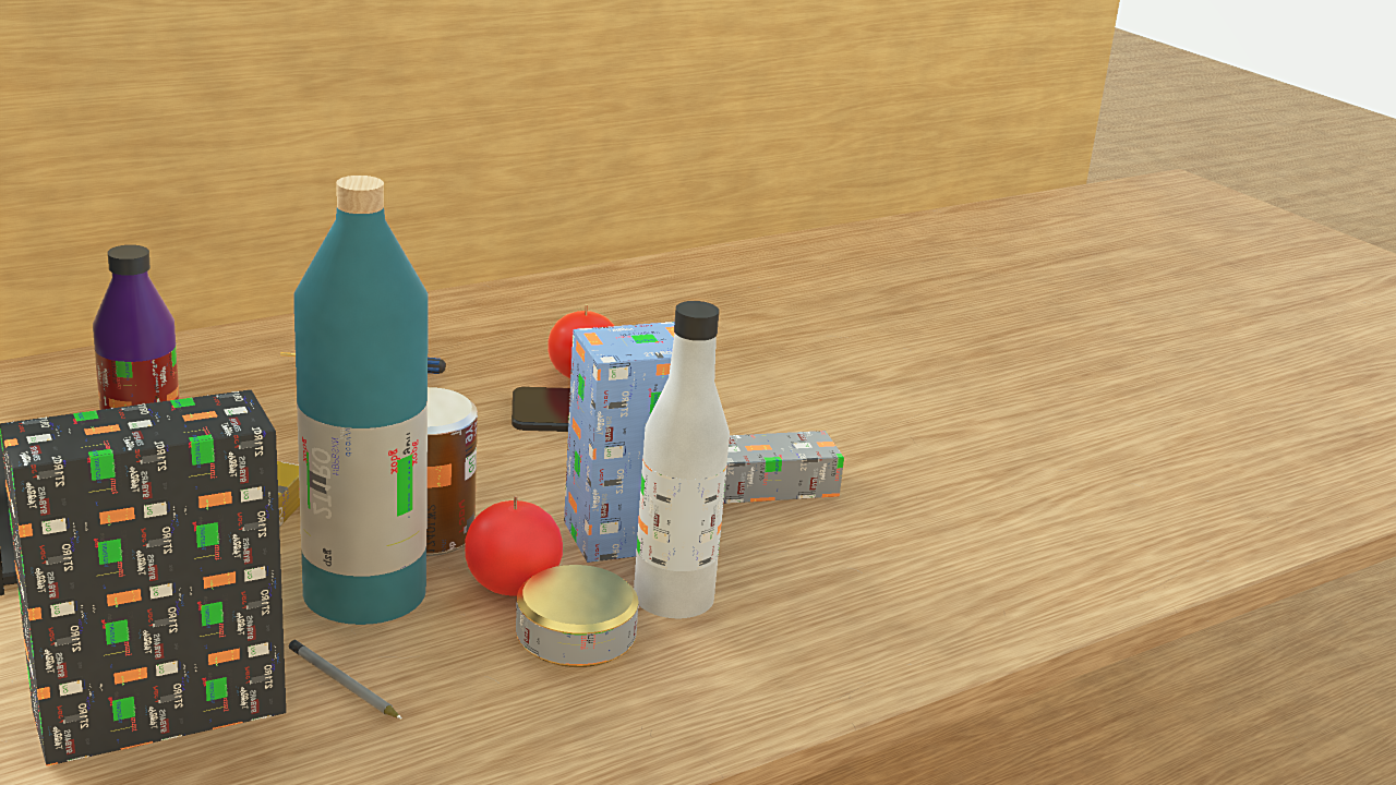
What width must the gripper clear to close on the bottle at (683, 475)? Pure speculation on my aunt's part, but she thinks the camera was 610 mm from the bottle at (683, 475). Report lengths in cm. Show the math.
Depth ≈ 117.4 cm
Edges: (644, 456), (726, 462)
Apparent size = √((726 - 644)² + (462 - 456)²) = 82 px
Focal length ≈ 1680 px
Physical size = depth × apparent size / focal length = 117.4 × 82 / 1680 = 5.7 cm
